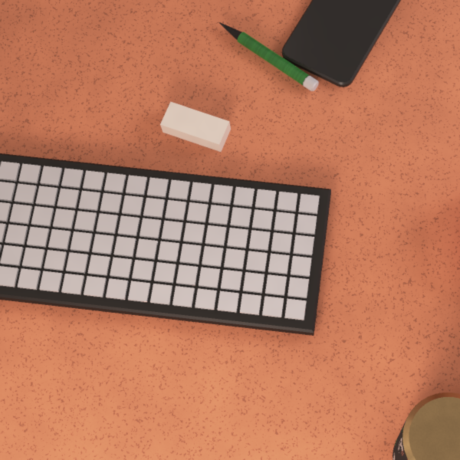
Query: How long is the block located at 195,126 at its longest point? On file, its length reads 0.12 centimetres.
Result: It looks closer to 5.9 centimetres, so I'd double-check that 0.12 centimetres.
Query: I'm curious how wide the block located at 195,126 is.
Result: 2.7 centimetres
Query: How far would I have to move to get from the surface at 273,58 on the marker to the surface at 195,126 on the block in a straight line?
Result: 9.8 centimetres
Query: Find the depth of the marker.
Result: 97.3 centimetres
